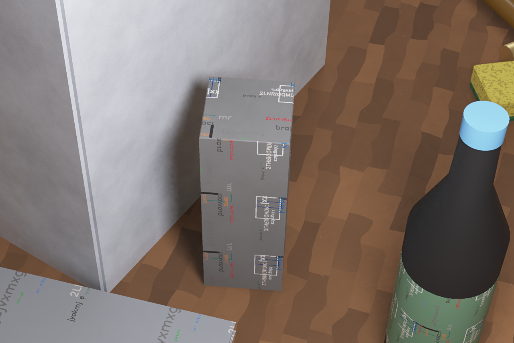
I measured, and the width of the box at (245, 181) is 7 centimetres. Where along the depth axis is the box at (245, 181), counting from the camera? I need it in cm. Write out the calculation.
True span ≈ 7.0 cm (as stated)
Edges: (200, 181), (288, 186)
Span in the image = √((288 − 200)² + (186 − 181)²) = 88 px
Focal length ≈ 1020 px
Depth = focal length × true span / span in the image = 1020 × 7.0 / 88 = 81.1 cm
